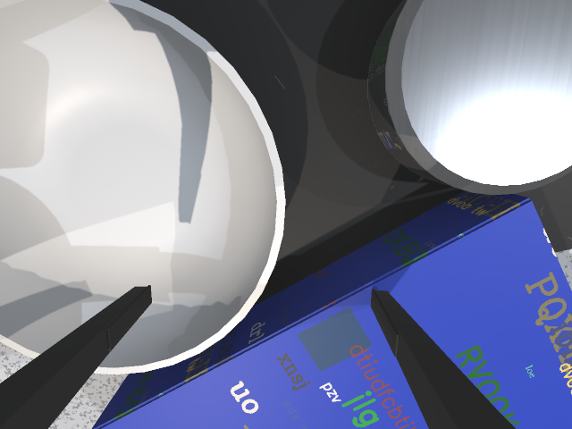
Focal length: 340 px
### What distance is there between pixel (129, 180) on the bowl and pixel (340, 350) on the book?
Straight line: 11.4 cm.

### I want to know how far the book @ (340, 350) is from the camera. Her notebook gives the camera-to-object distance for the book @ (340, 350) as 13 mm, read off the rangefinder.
About 13.4 cm, going by the photo. Is 13 mm a typo?

